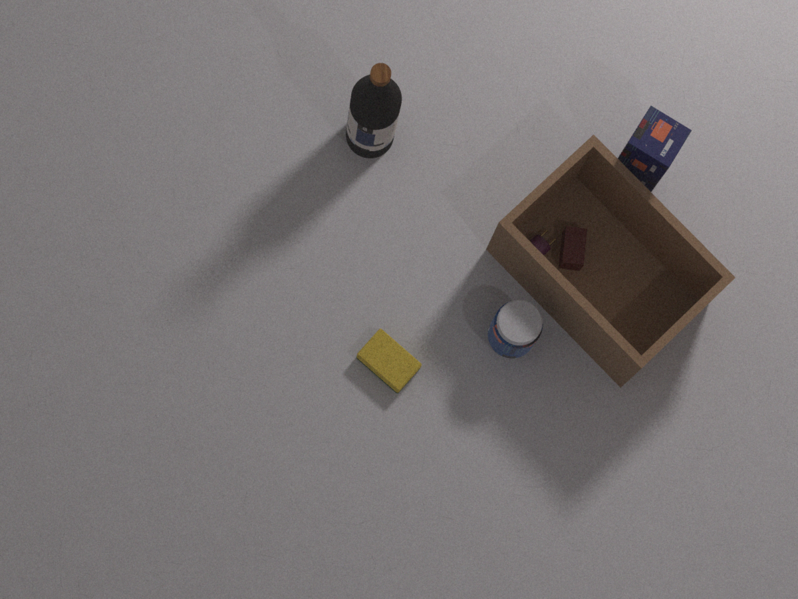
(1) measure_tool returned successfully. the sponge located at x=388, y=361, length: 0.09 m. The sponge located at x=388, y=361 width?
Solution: 0.06 m
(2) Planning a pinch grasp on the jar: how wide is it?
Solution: 0.08 m wide.
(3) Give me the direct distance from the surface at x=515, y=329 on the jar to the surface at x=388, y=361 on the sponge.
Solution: It comes to 0.22 m.
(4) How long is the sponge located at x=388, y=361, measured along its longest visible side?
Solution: 0.09 m, as you mentioned.
